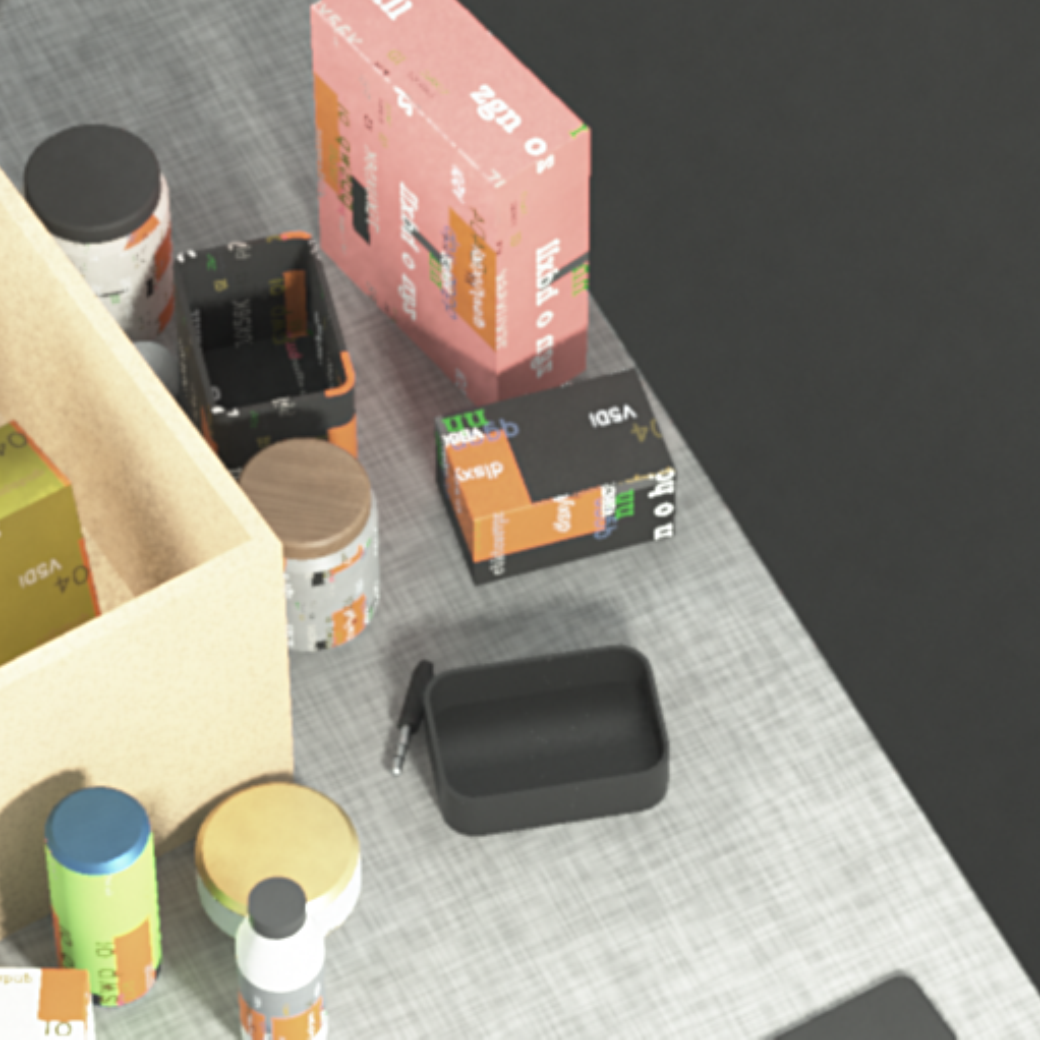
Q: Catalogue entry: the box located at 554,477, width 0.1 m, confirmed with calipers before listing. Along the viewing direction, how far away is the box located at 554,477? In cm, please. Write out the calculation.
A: Actual span = 10.0 cm (your figure)
Endpoints: (443, 504), (667, 448)
Span in pixels = sqrt((667 - 443)^2 + (504 - 448)^2) = 231 px
Focal length ≈ 6640 px
Depth = focal length * actual span / span in pixels = 6640 * 10.0 / 231 = 287.4 cm
